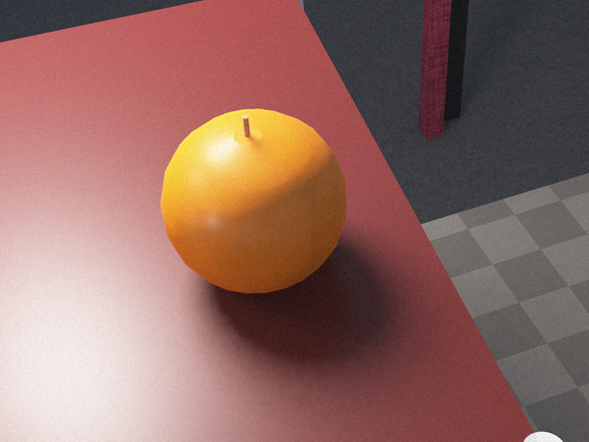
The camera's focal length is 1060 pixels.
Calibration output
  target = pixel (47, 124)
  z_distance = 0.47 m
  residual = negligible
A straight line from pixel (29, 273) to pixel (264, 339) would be 0.098 m long.
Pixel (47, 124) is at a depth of 0.47 m.
